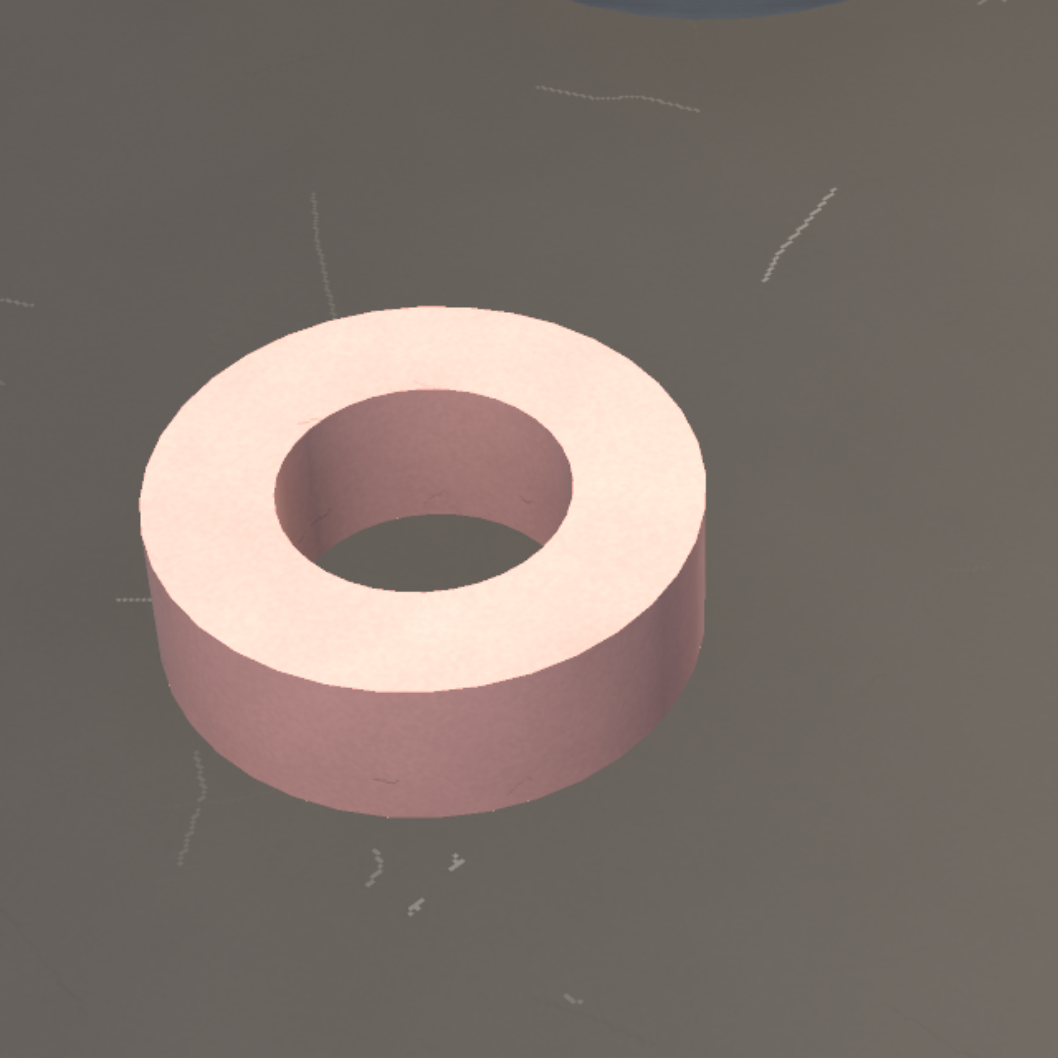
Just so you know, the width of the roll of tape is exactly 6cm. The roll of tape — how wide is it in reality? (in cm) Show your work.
Physical size ≈ 6.0 cm (from the question)
So the width is 6.0 cm.
